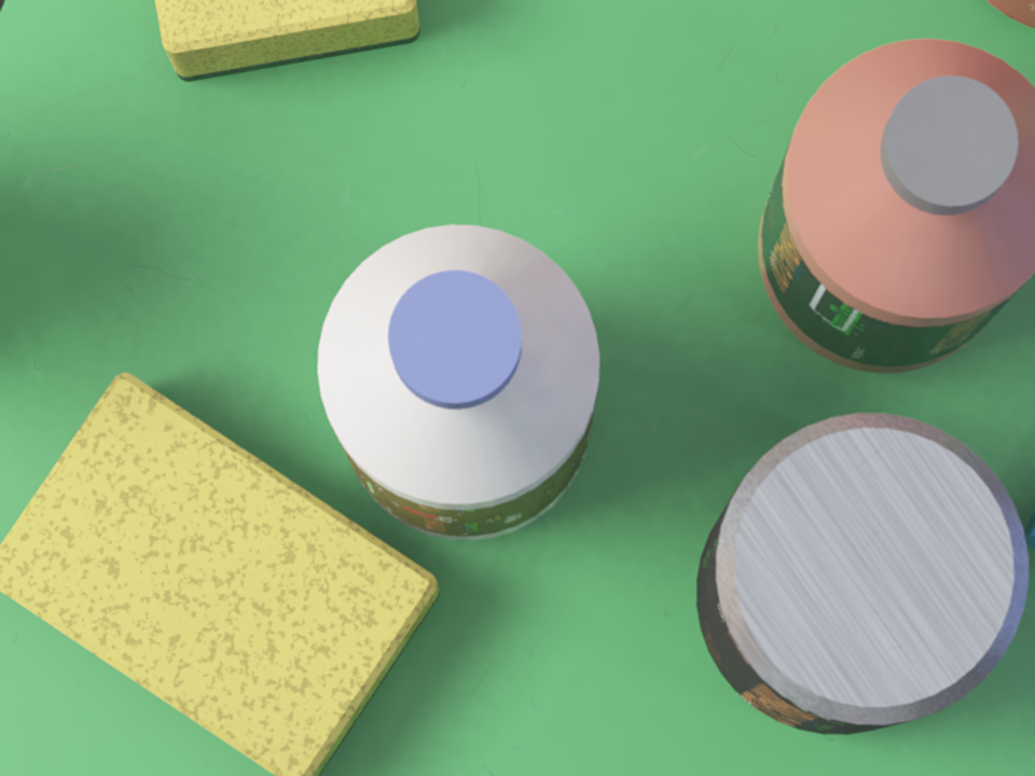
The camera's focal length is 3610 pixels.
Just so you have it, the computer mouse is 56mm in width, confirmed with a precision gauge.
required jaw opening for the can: 74mm
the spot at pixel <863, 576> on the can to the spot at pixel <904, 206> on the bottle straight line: 88mm
